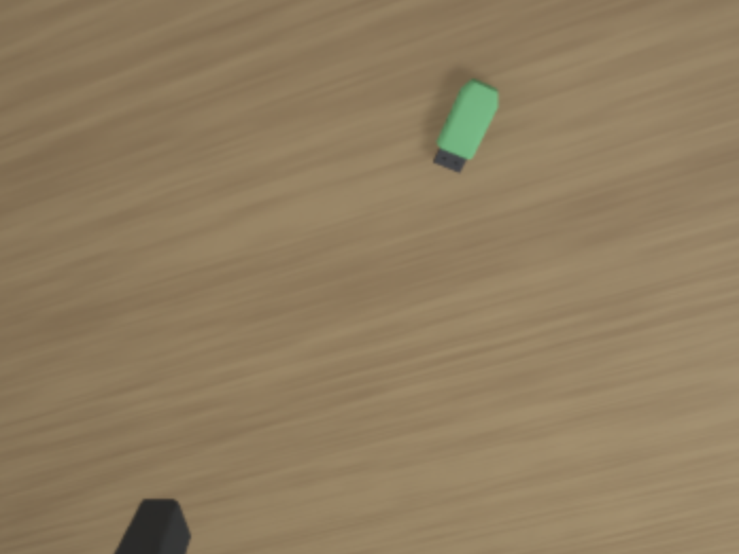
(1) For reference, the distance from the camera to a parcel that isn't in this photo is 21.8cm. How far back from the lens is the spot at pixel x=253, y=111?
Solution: ~34.4cm.
